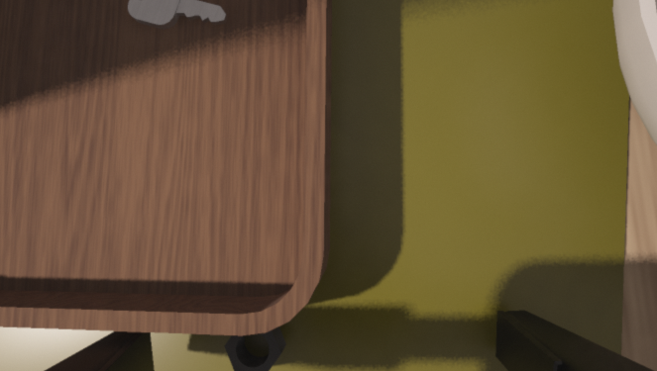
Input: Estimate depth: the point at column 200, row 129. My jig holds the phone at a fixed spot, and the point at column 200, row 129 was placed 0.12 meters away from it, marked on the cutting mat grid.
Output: 0.12 meters
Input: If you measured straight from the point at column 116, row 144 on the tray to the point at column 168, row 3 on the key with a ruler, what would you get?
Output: Roughly 0.055 meters
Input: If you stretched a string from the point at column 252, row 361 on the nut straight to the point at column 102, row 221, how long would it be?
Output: Roughly 0.072 meters
